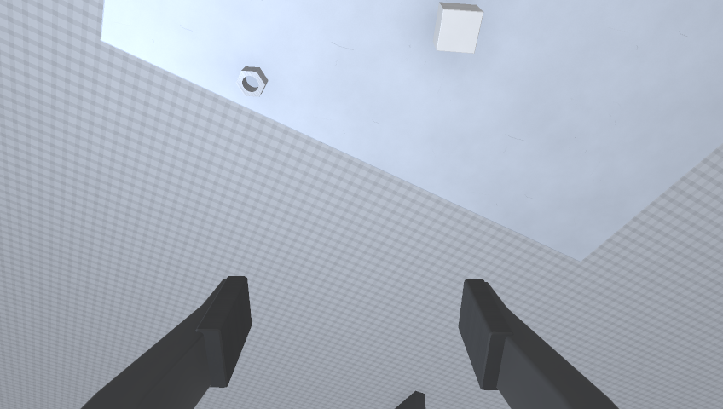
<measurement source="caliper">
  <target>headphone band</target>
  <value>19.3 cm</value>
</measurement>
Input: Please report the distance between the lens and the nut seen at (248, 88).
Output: 39.9 cm
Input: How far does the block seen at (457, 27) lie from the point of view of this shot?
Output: 33.1 cm
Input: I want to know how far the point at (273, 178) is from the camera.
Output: 127.7 cm
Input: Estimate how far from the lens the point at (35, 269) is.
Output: 160 cm
